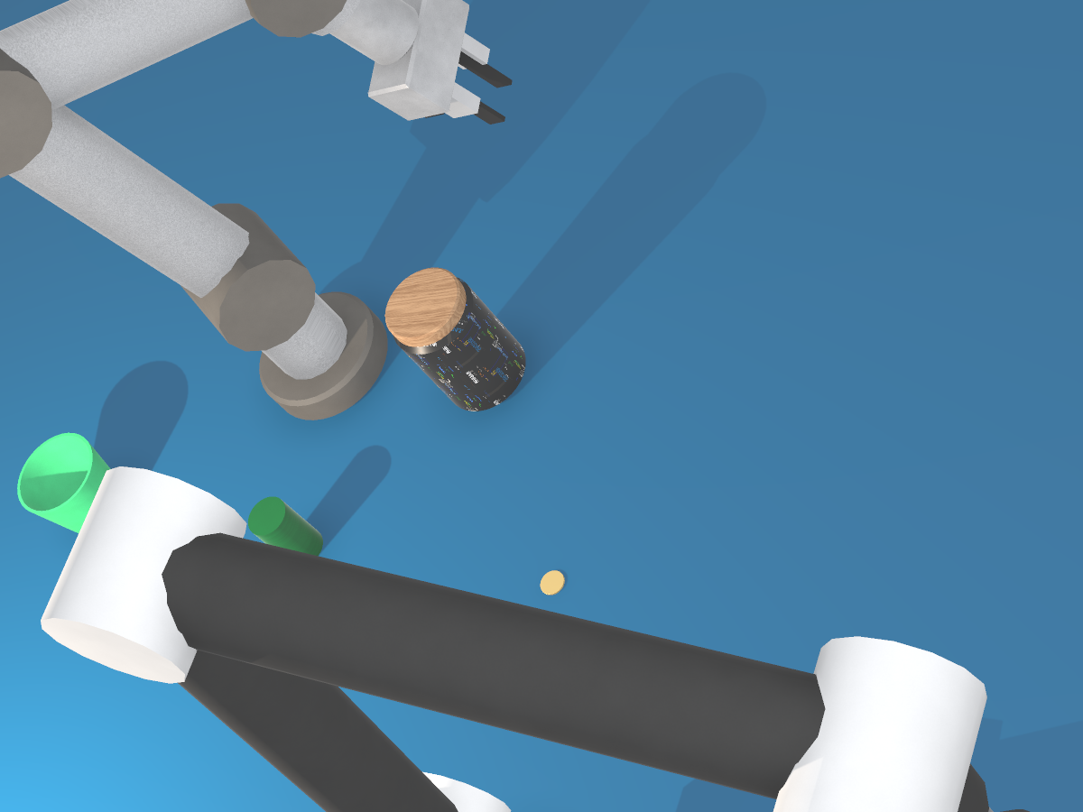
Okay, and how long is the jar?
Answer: 0.14 meters
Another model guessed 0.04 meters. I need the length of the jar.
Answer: 0.14 meters
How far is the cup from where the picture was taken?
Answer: 2.14 meters
